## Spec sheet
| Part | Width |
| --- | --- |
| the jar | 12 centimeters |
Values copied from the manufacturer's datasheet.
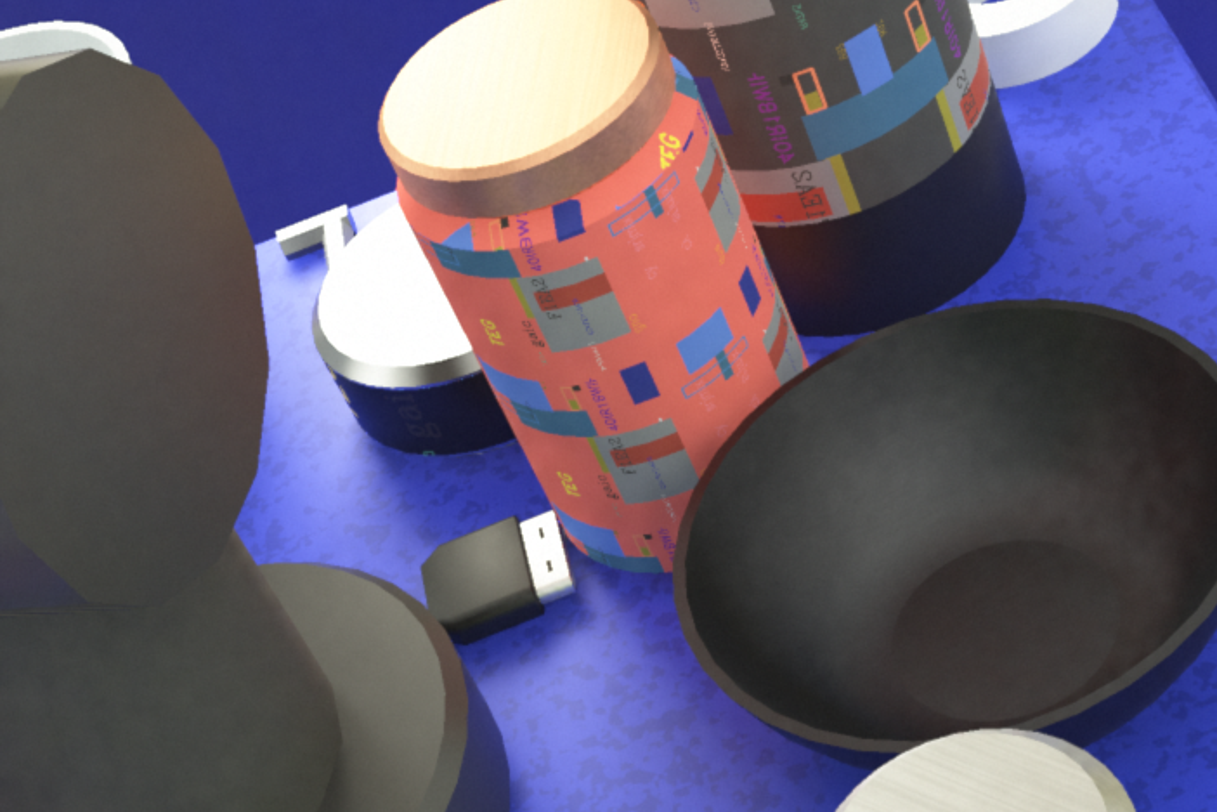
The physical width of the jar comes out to 12 centimeters.
